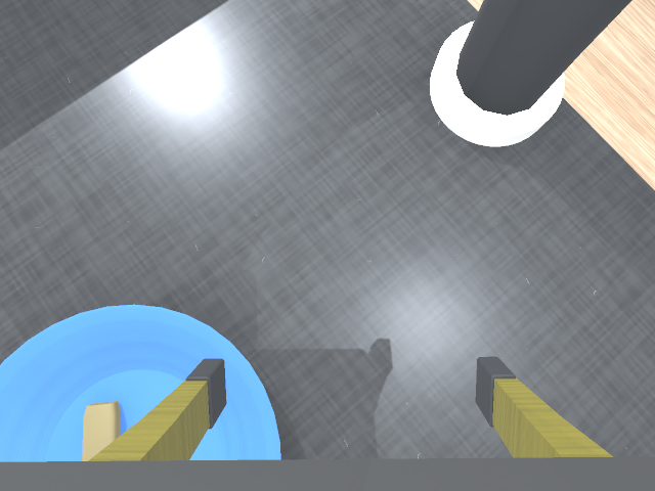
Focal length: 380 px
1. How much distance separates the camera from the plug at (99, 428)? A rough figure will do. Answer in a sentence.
The z-distance from the camera to the plug at (99, 428) is 23cm.
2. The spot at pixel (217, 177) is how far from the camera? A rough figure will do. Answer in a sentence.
The depth of the spot at pixel (217, 177) is 27cm.
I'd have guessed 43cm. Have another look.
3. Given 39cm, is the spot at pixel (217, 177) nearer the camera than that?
yes
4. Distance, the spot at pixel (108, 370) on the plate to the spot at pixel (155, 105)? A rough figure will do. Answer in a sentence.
In the real scene, the spot at pixel (108, 370) on the plate and the spot at pixel (155, 105) are separated by 18cm, point to point.
